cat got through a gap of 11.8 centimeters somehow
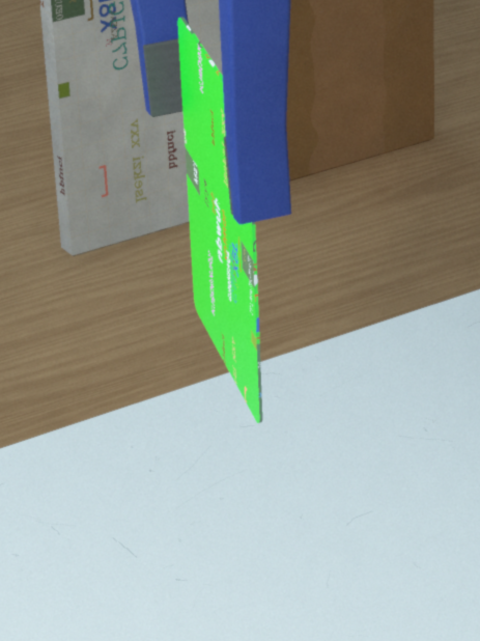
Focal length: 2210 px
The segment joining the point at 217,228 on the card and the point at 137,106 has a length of 224 centimeters.
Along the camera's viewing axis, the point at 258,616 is 91.8 centimeters out.
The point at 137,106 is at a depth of 275.5 centimeters.
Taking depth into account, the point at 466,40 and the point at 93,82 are 89.5 centimeters apart.
